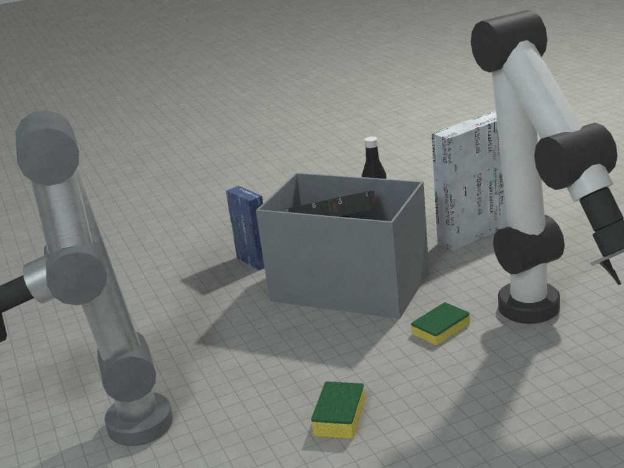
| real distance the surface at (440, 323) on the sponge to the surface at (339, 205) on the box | 1 ft |
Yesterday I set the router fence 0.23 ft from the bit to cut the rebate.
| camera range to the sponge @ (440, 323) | 6 ft |
